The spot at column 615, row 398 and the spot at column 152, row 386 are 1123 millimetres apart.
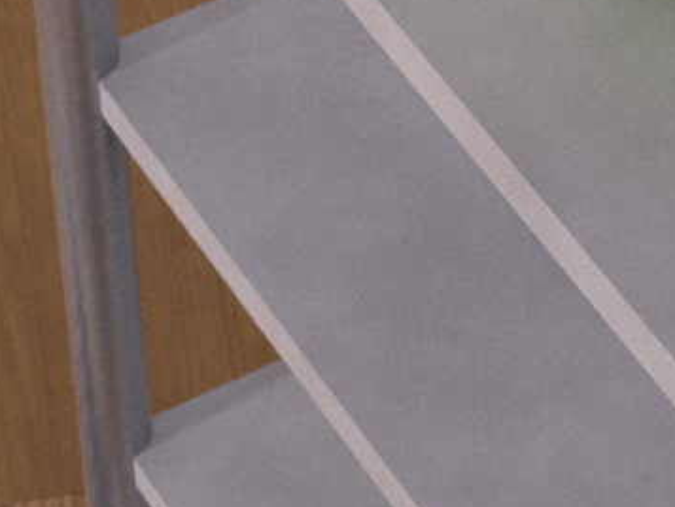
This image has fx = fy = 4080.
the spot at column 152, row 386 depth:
1741 millimetres
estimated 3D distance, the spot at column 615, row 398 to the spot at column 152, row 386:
1123 millimetres
